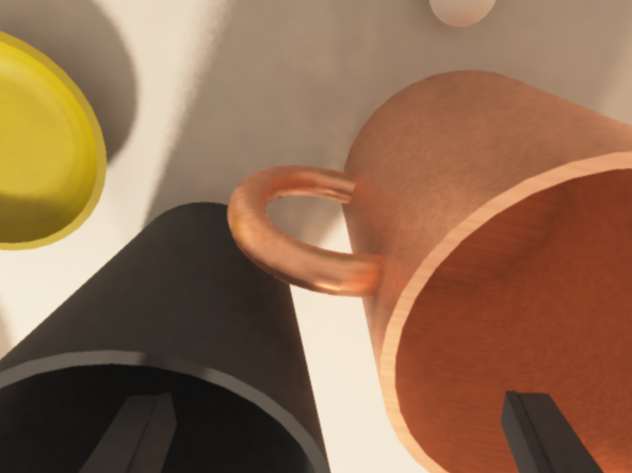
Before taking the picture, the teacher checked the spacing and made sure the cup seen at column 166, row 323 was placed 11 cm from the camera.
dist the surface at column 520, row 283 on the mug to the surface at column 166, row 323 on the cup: 14.6 cm.
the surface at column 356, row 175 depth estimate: 17.2 cm.
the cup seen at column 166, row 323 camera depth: 11 cm.
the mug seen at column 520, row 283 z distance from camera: 20.4 cm.
